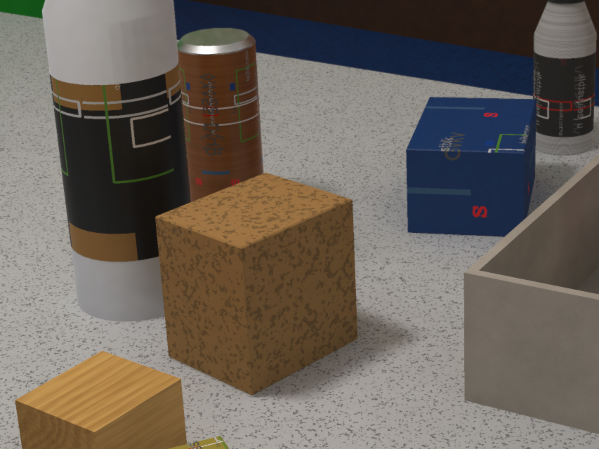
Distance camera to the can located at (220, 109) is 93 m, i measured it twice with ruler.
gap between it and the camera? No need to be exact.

93 m can't be right. It looks like about 93 centimeters.

